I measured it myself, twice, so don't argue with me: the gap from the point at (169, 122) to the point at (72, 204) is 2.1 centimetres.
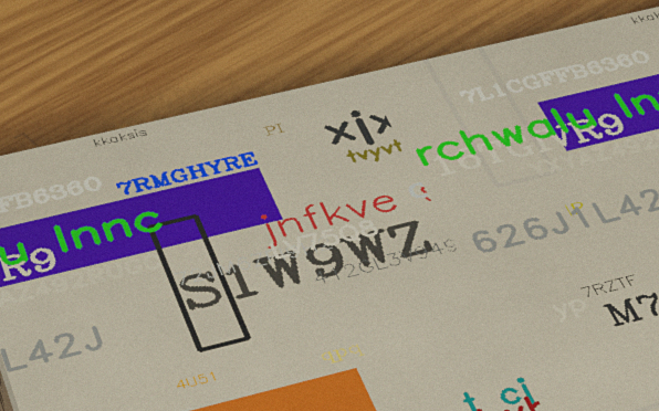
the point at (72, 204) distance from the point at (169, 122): 2.1 centimetres
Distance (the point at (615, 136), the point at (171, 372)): 7.5 centimetres
